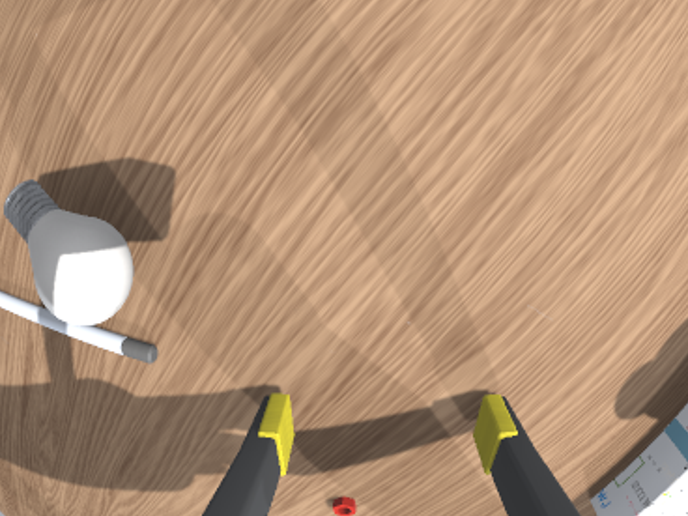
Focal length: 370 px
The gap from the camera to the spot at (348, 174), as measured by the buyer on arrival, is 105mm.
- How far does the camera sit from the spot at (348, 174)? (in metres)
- 0.105 m.
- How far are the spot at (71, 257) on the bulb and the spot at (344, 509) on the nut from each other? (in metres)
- 0.158 m.
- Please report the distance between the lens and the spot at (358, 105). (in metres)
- 0.099 m.
